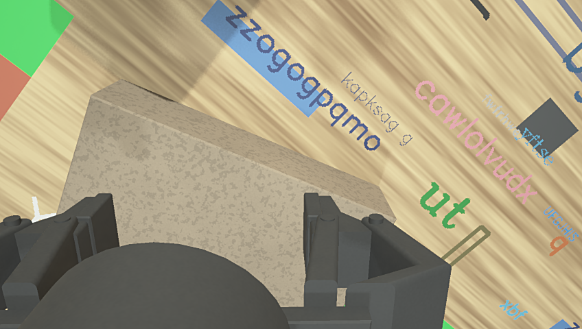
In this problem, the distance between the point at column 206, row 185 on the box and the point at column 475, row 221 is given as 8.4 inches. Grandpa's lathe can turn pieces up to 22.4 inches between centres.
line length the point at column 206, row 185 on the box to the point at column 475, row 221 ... 8.4 inches
